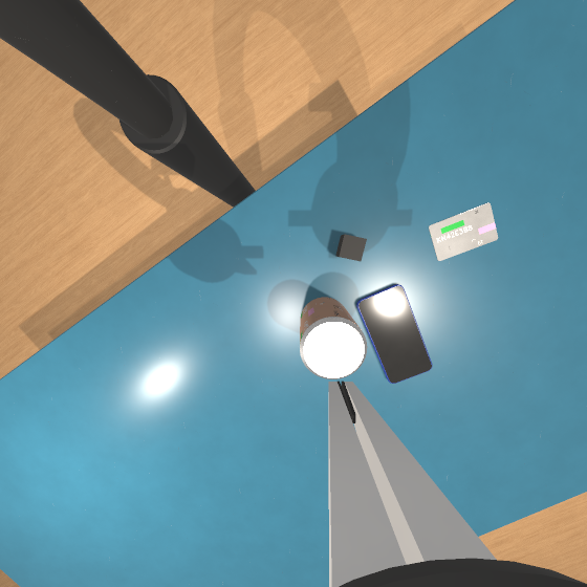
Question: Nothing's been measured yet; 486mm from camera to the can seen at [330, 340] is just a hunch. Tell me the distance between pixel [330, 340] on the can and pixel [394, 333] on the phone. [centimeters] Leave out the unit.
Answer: 15.4

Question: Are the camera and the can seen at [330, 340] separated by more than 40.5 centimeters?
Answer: No.

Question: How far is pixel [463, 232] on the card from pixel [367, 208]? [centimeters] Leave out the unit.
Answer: 14.1

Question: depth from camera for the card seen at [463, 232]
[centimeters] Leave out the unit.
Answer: 32

